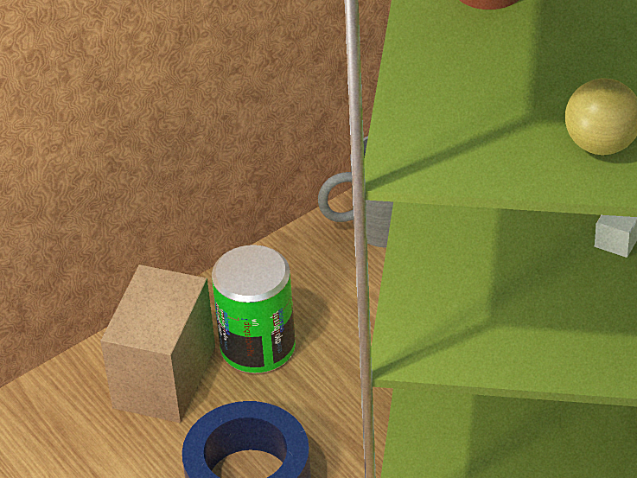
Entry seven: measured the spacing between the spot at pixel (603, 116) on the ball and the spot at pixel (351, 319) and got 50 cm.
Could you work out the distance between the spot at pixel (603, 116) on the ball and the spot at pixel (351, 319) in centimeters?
50
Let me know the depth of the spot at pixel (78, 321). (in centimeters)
192
